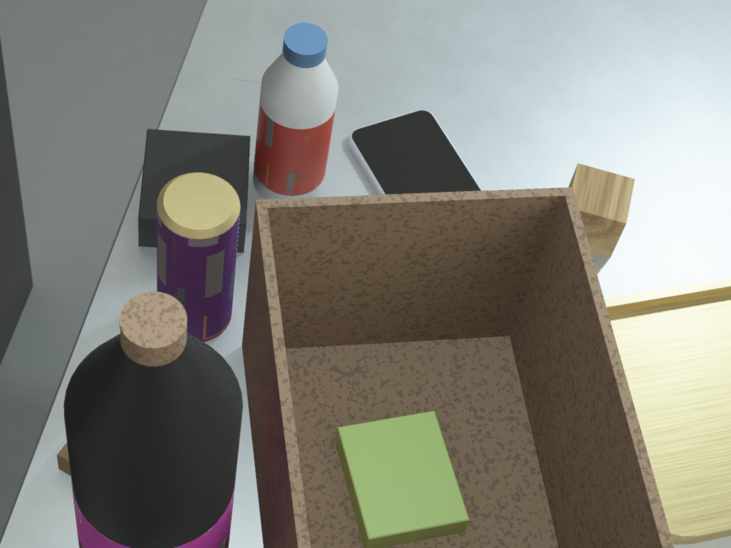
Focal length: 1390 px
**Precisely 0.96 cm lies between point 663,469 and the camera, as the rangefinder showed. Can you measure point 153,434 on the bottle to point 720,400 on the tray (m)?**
They're about 0.5 m apart.

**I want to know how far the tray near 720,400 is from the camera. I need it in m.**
Approximately 0.999 m.

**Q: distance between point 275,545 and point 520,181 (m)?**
~0.398 m

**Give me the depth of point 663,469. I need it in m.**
I think there's been a mix-up: it looks like 0.962 m, not 0.96 cm.

